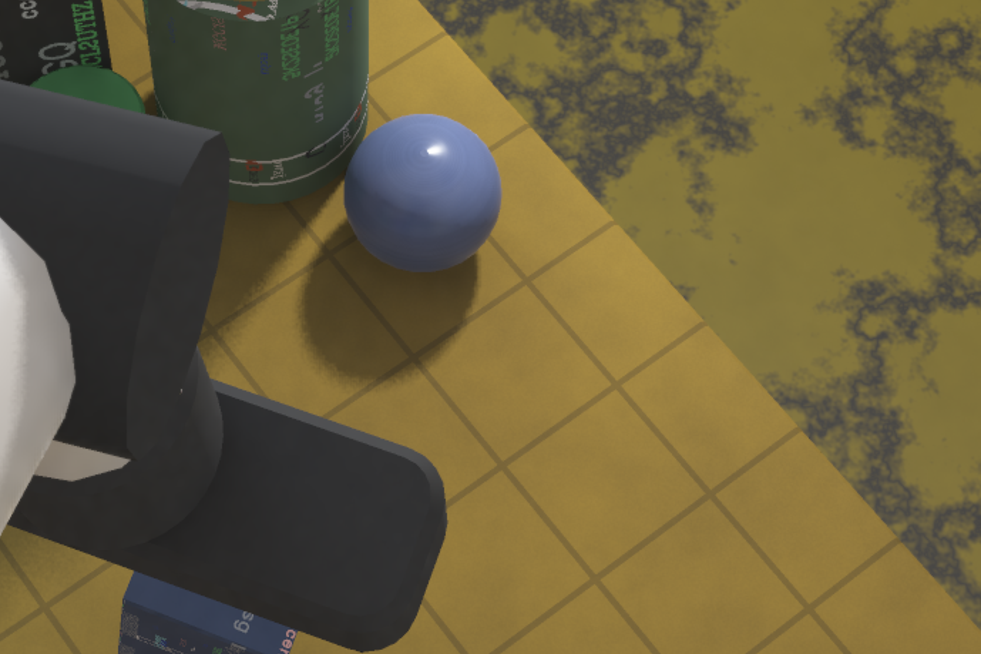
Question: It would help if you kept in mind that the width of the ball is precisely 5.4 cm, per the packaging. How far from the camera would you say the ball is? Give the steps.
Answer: Real span ≈ 5.4 cm (your figure)
Edges: (345, 193), (500, 193)
Span in the image = 500 − 345 = 155 px
Focal length ≈ 2560 px
Depth = focal length × real span ÷ span in the image = 2560 × 5.4 ÷ 155 = 89.2 cm
